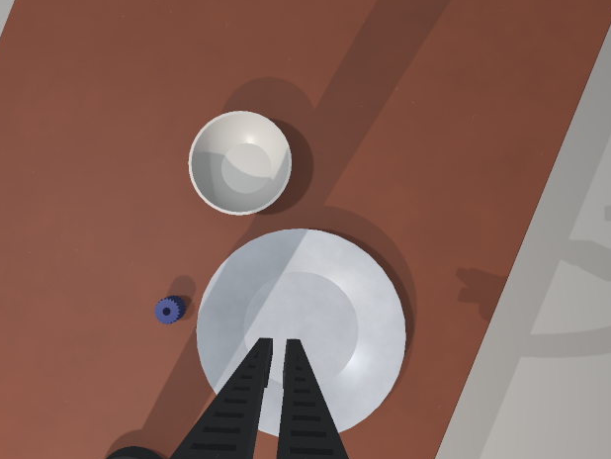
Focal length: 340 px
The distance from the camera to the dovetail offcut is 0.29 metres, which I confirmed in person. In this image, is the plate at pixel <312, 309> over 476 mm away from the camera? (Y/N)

N

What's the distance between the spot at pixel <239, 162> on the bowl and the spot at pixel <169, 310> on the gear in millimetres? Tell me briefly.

roughly 180 mm

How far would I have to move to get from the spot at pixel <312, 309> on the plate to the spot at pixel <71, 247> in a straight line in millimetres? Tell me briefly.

approx 281 mm

